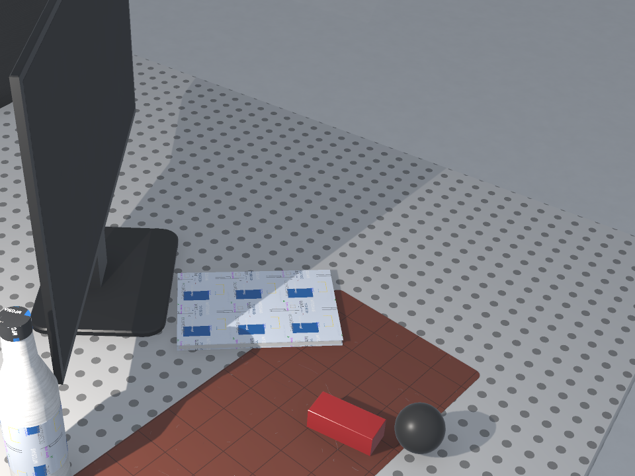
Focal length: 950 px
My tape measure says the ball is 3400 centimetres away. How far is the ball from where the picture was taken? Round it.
About 103 centimetres, going by the photo. Is 3400 centimetres a typo?
